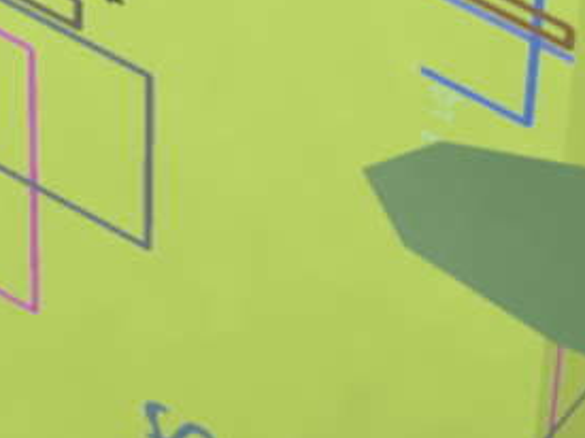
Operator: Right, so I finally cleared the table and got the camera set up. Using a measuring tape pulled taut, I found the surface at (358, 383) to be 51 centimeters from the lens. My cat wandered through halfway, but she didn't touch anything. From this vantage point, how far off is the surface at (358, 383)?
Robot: 51 centimeters
